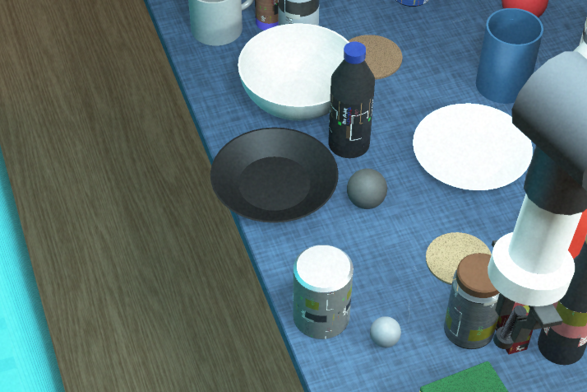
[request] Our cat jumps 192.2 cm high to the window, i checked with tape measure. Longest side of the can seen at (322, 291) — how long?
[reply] ~12.4 cm
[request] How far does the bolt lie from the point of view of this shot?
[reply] ~99.9 cm
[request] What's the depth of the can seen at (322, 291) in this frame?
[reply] ~133.8 cm
